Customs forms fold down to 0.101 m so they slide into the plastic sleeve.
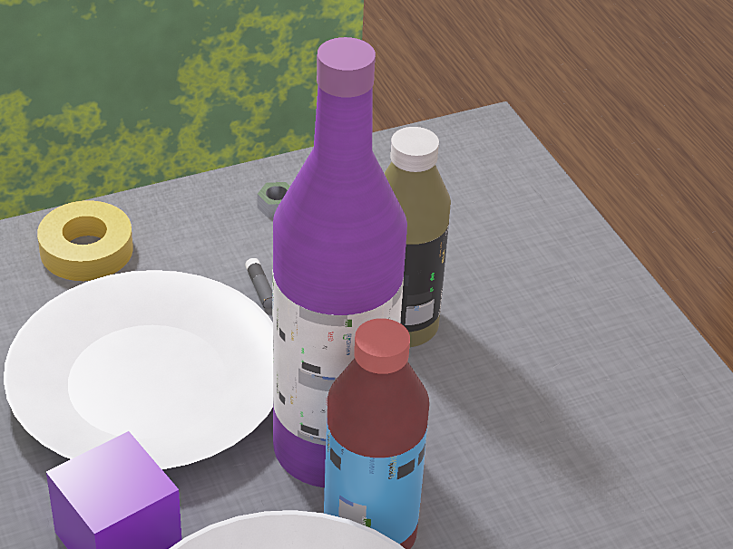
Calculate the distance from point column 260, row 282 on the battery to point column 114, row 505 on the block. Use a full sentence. A string stretched from point column 260, row 282 on the battery to point column 114, row 505 on the block would measure 0.256 m.
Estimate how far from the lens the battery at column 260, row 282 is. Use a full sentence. The camera depth at the battery at column 260, row 282 is 1.115 m.
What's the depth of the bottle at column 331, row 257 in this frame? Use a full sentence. The depth of the bottle at column 331, row 257 is 0.865 m.
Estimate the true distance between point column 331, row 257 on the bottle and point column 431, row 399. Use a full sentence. Measured point to point, point column 331, row 257 on the bottle and point column 431, row 399 are 0.217 m apart.
